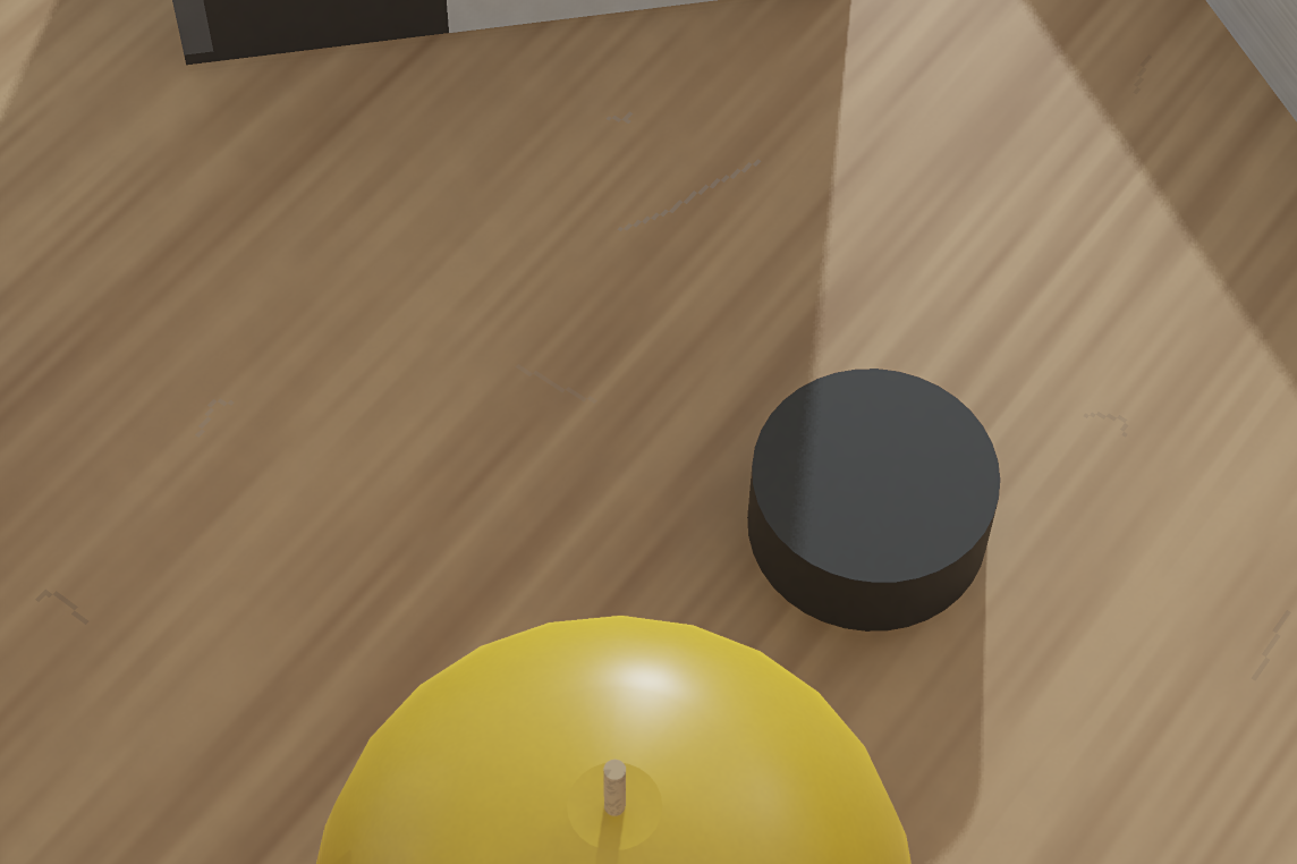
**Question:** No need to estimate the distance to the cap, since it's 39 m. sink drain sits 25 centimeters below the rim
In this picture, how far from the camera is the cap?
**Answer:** That 39 m doesn't fit this picture. I'd estimate 39 centimeters.

